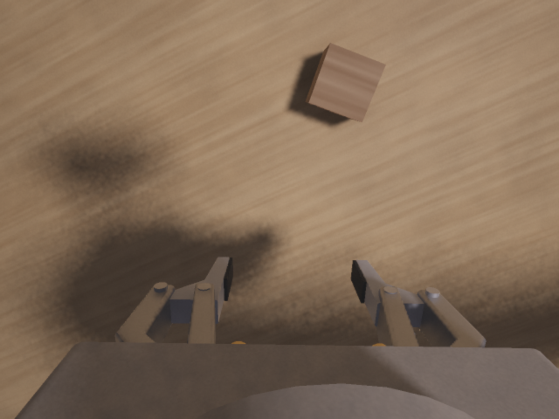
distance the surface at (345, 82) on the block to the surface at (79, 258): 9.5 in
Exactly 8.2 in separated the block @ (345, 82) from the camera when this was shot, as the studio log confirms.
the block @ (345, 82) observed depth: 8.2 in
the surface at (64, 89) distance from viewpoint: 9.6 in
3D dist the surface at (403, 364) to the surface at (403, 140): 8.1 in
